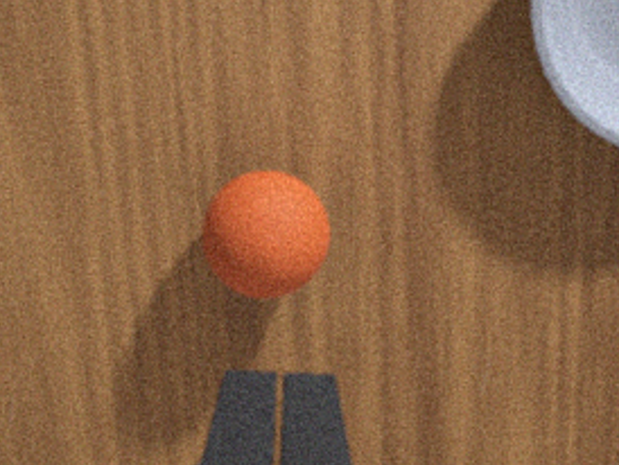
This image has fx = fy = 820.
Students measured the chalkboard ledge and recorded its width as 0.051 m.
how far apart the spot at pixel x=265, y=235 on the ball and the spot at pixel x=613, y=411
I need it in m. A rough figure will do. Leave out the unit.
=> 0.17
